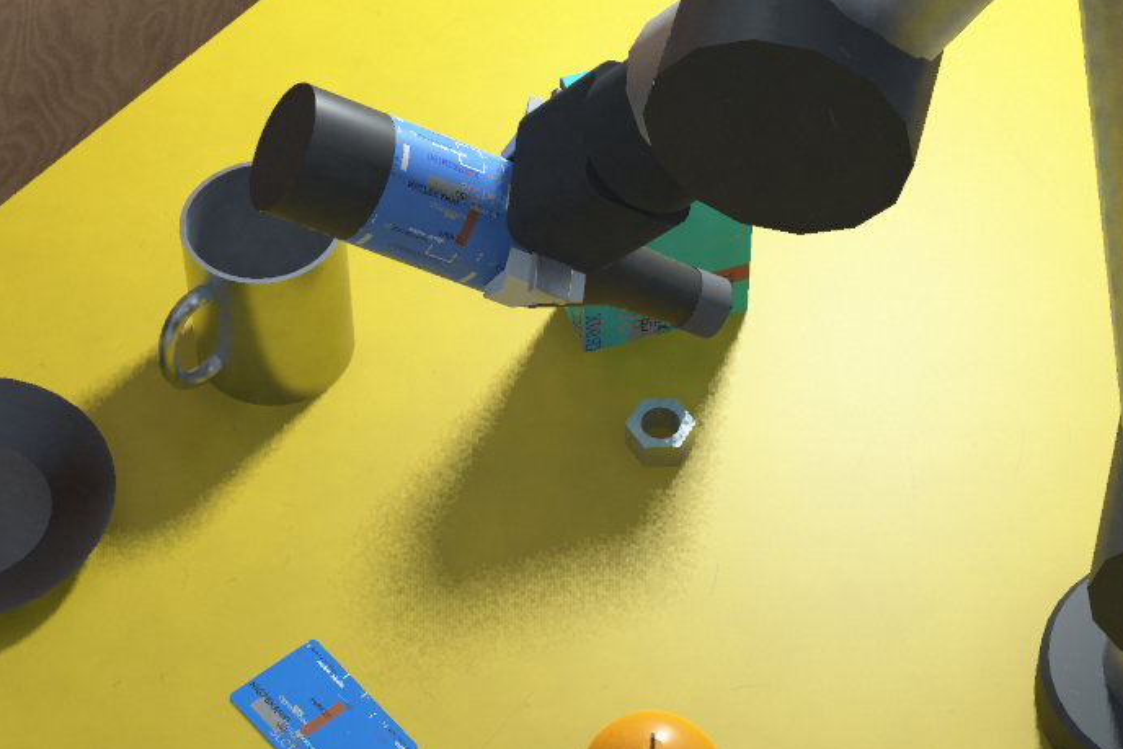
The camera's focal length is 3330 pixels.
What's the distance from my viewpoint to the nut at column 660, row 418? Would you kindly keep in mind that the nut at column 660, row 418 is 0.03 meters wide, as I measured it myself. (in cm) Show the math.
Real span: about 3.0 cm, as given
Endpoints: (625, 432), (694, 432)
Apparent span = 694 - 625 = 69 px
Depth = focal length * real span / apparent span = 3330 * 3.0 / 69 = 144.8 cm
